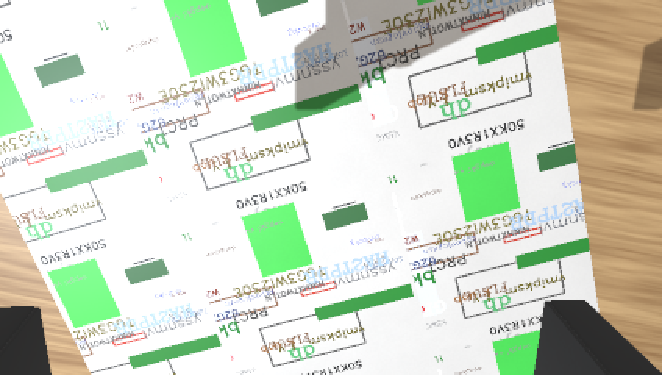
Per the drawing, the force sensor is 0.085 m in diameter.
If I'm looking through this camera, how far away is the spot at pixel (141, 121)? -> 0.219 m
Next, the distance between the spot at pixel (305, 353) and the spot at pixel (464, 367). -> 0.067 m
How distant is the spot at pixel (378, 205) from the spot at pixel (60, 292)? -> 0.132 m
